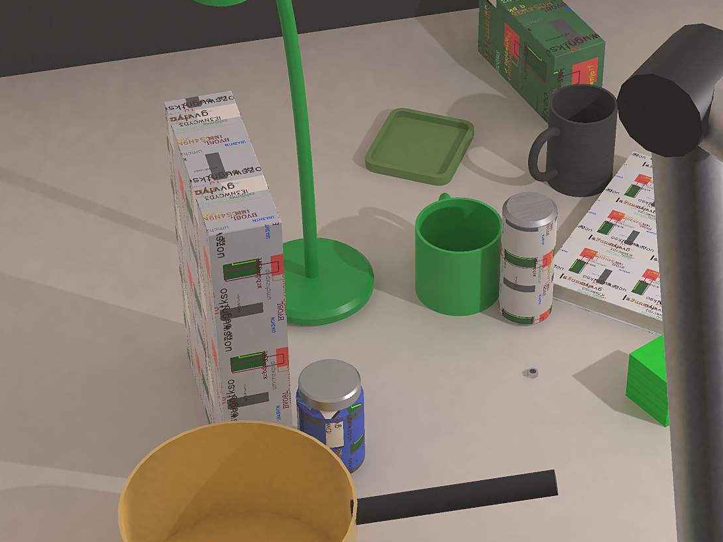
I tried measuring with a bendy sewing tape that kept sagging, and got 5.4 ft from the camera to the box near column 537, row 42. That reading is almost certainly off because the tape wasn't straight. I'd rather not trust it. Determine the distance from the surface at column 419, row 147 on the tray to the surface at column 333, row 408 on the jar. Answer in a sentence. From the surface at column 419, row 147 on the tray to the surface at column 333, row 408 on the jar it is 1.7 ft.
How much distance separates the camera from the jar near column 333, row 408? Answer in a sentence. Along the camera's viewing axis, the jar near column 333, row 408 is 6.1 ft out.
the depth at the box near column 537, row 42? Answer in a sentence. The distance from the camera to the box near column 537, row 42 is 7.5 ft.
